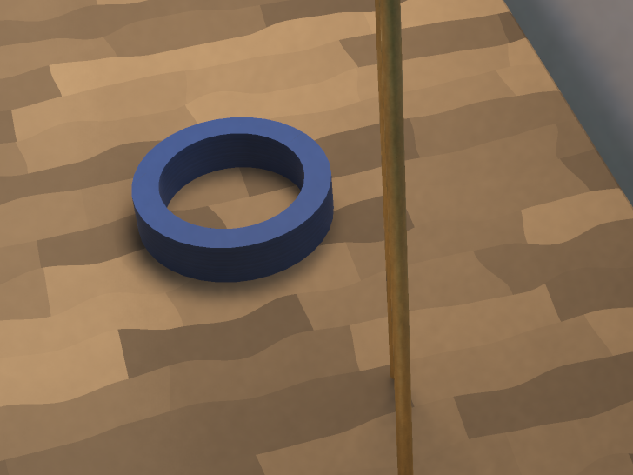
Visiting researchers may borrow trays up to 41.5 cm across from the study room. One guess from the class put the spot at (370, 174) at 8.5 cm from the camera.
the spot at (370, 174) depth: 81.5 cm
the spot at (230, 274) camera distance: 75.7 cm
